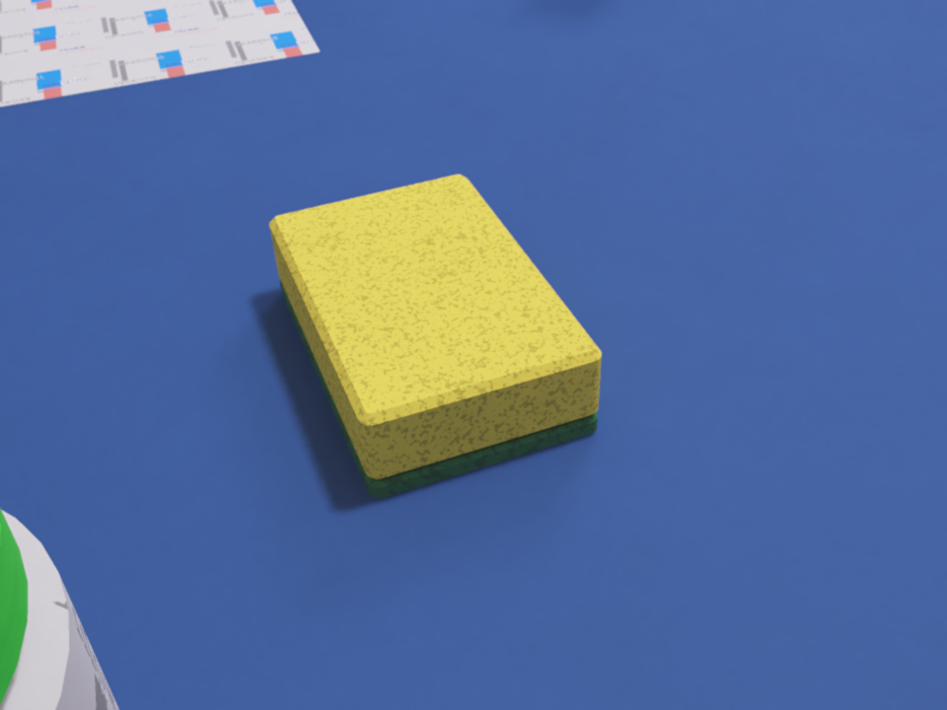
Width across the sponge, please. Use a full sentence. The true width of the sponge is 69 millimeters.
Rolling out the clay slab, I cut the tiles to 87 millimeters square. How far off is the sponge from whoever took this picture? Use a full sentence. Measured from the camera, the sponge is 274 millimeters away.
